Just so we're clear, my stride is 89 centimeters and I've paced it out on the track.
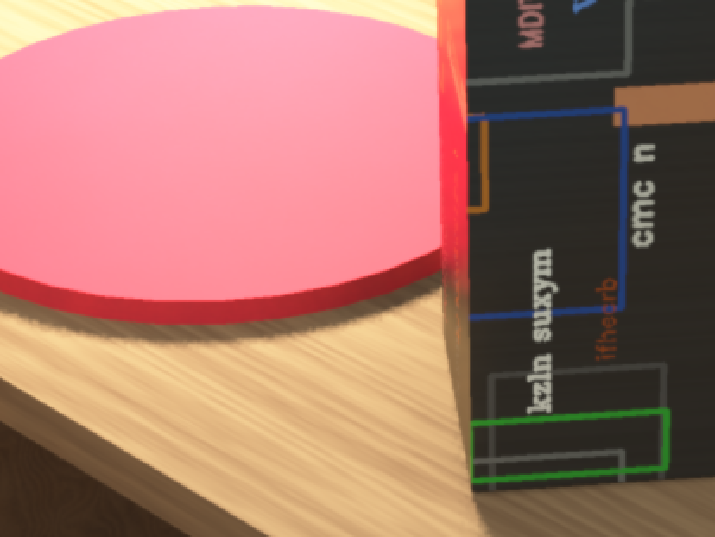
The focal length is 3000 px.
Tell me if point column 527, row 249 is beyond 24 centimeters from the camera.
Yes
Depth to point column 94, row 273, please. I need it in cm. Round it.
About 43 centimeters
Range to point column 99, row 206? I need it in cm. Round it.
About 45 centimeters
